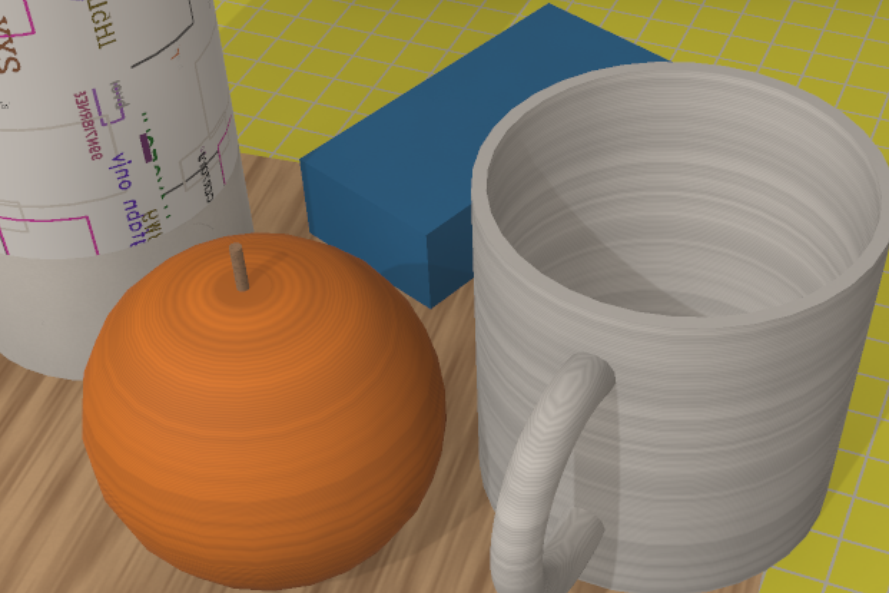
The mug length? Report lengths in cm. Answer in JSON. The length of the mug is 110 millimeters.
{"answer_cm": 11}
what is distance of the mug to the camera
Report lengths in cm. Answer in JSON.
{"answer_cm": 26.2}
